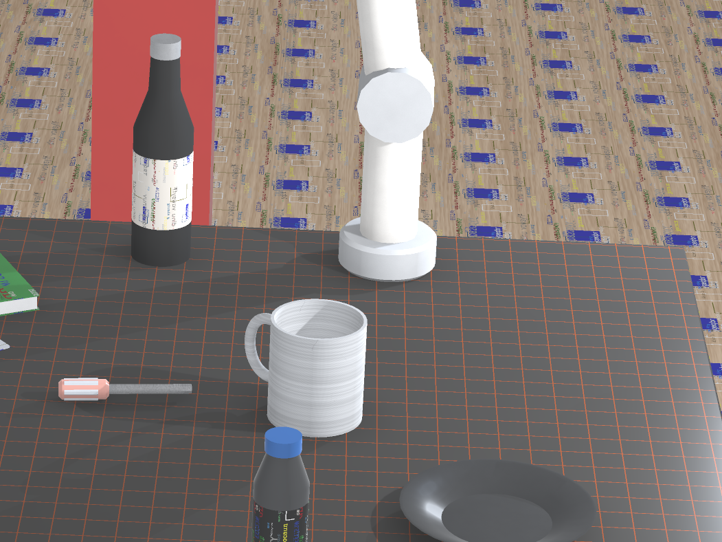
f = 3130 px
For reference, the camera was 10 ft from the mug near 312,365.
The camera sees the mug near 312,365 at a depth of 10 ft.
